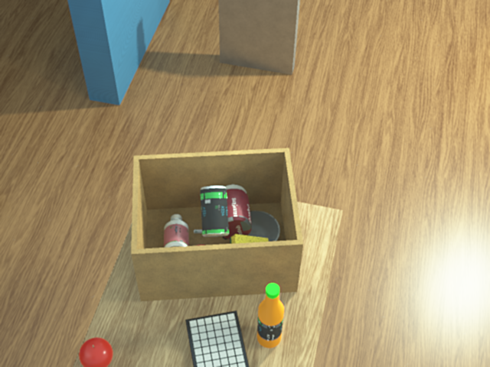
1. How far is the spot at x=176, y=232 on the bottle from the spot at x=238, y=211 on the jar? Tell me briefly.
The distance is about 0.6 ft.
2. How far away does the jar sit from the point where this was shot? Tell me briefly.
Roughly 6.1 ft.
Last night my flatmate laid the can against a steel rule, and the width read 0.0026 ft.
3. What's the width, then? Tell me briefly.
0.0026 ft can't be right. It looks like about 0.2 ft.
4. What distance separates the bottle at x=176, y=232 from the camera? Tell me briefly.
6.2 ft, roughly.
